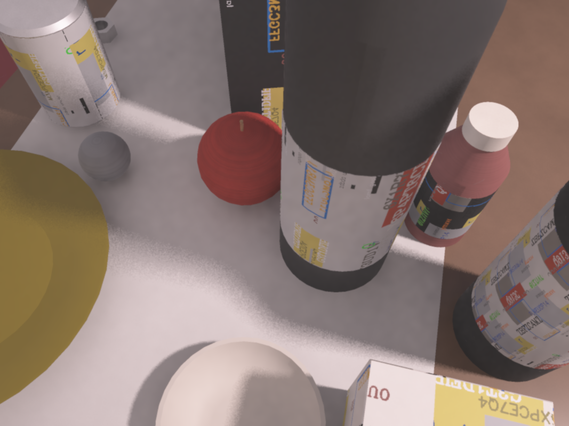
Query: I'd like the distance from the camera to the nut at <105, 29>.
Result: 0.501 m.
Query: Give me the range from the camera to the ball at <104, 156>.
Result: 0.383 m.
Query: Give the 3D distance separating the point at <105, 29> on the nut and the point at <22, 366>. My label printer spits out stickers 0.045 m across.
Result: 0.354 m.
